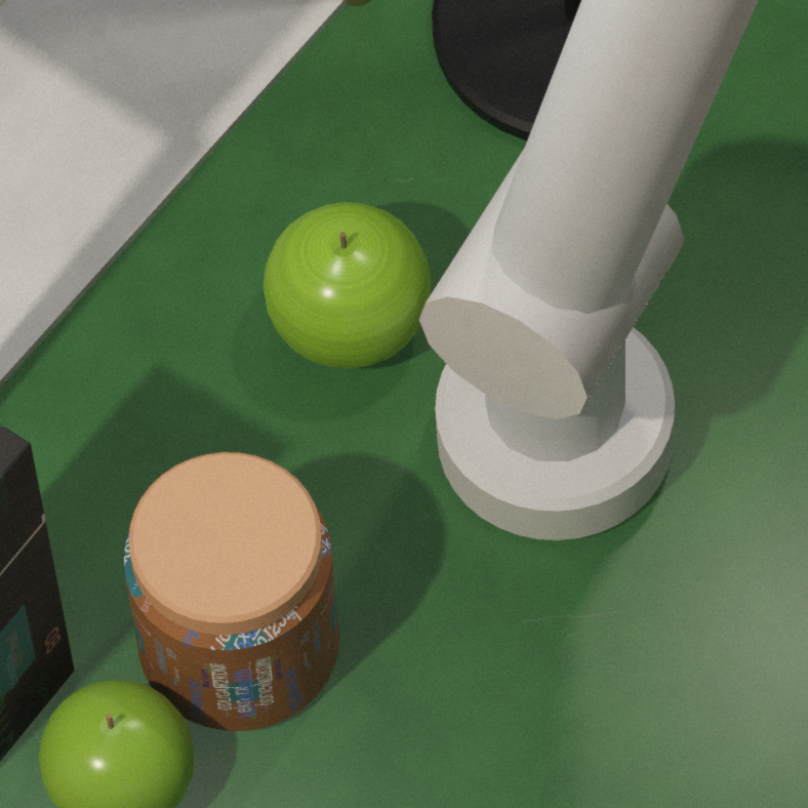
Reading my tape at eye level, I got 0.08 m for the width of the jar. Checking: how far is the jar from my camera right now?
2.16 m
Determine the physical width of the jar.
0.08 m
